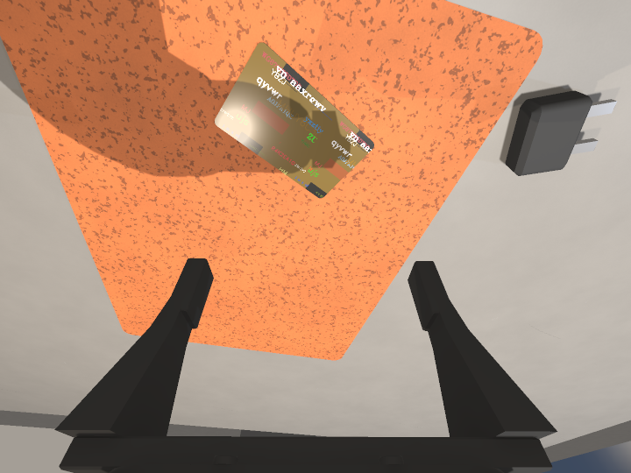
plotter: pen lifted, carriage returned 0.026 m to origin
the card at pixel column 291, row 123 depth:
0.17 m
